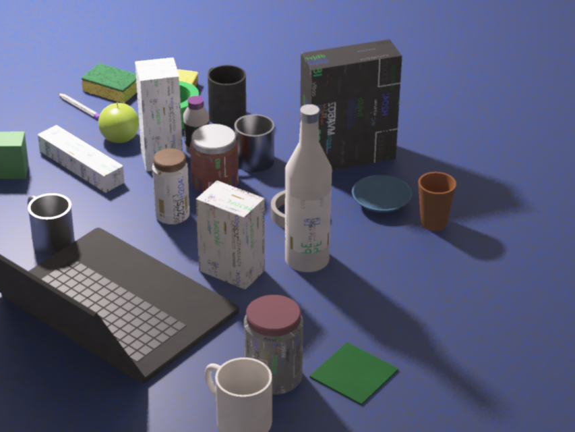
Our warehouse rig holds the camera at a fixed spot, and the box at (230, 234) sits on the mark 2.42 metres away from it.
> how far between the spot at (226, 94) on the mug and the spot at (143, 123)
About 0.22 metres.
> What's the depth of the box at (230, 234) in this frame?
2.42 metres.
